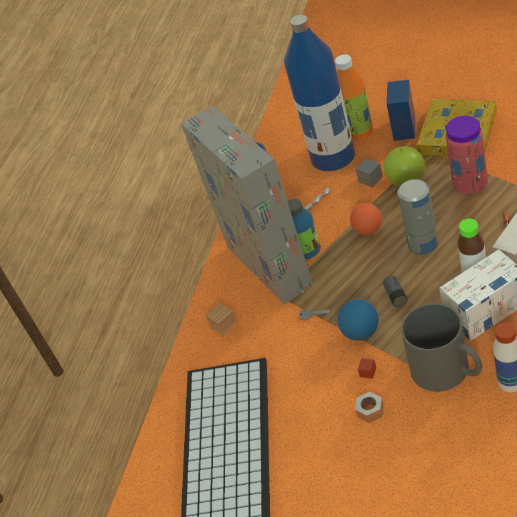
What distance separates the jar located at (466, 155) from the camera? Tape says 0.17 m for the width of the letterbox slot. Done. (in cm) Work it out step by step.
True span ~ 14.3 cm
Opposite edges: (461, 115), (472, 193)
Apparent span = sqrt((472 - 461)**2 + (193 - 115)**2) = 79 px
Focal length ~ 1070 px
Distance from the camera = focal length * true span / apparent span = 1070 * 14.3 / 79 = 193.7 cm
